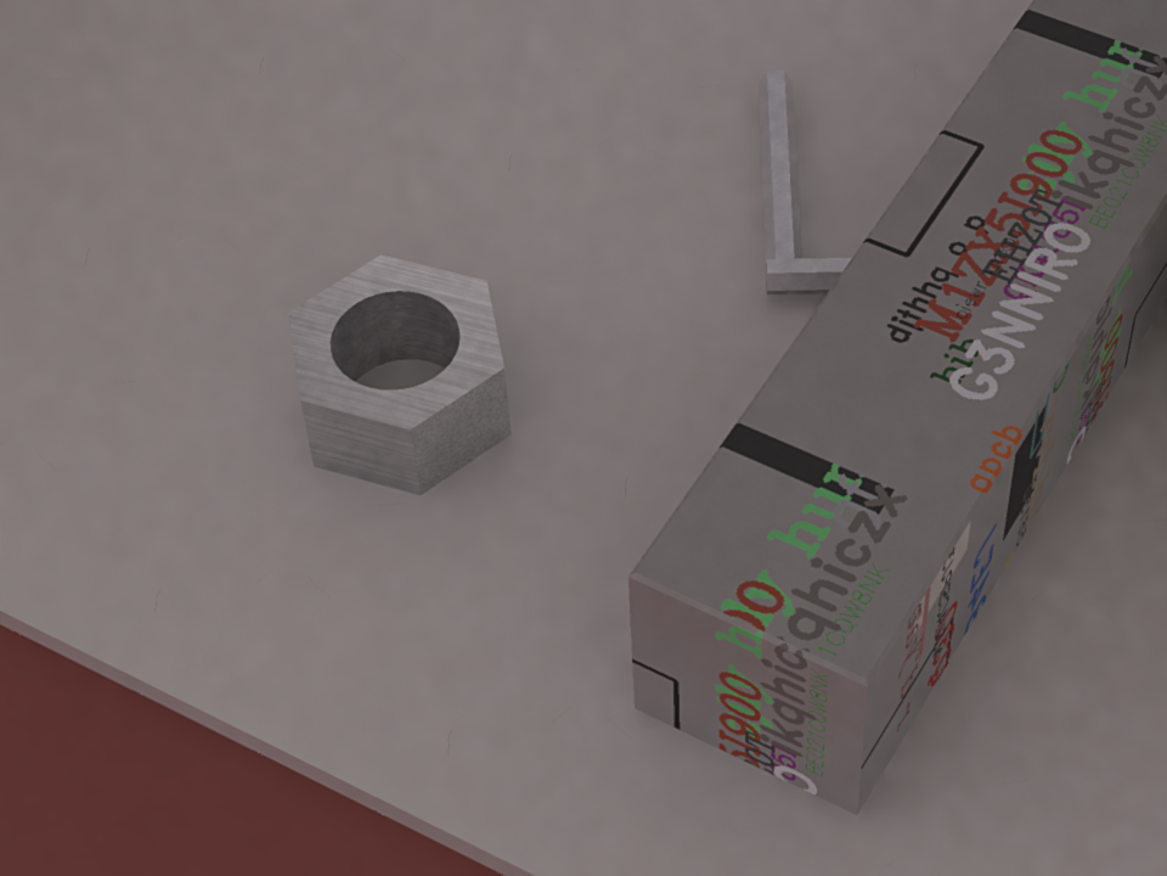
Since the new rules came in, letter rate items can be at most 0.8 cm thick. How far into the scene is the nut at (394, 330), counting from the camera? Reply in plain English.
In camera coordinates, the nut at (394, 330) has a depth of 50.4 cm.

